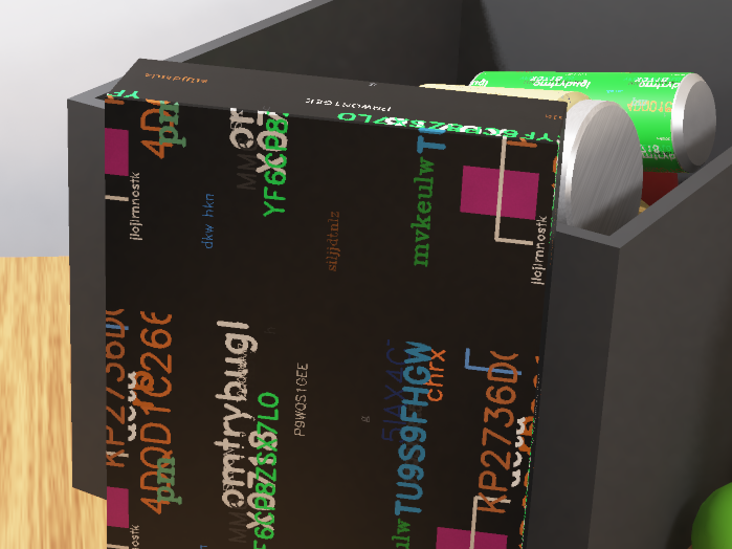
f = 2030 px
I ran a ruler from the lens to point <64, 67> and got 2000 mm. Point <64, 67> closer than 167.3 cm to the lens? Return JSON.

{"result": false}

